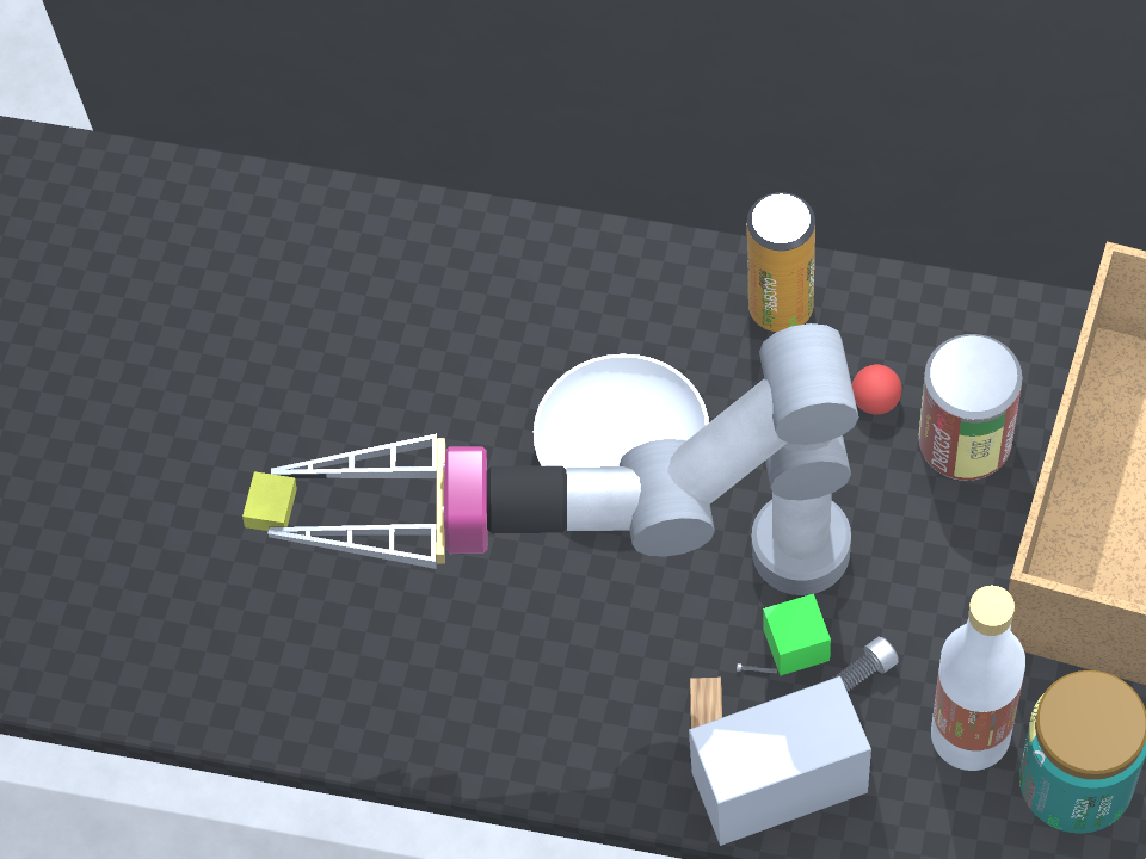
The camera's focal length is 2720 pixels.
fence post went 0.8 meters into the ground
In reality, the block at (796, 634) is 0.04 meters wide.
